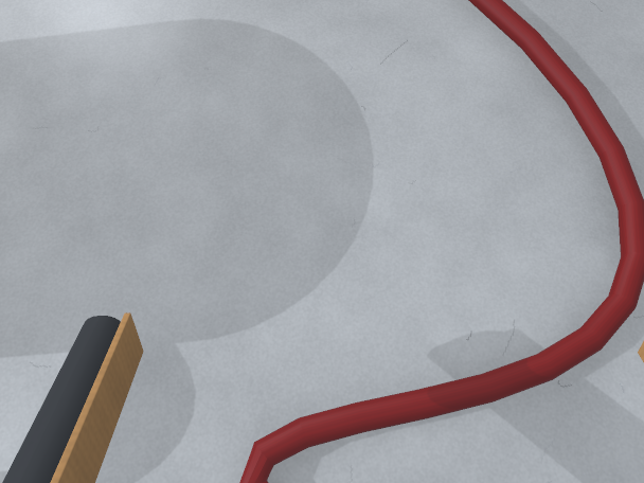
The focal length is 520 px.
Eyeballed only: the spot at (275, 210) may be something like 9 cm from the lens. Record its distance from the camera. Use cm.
14.3

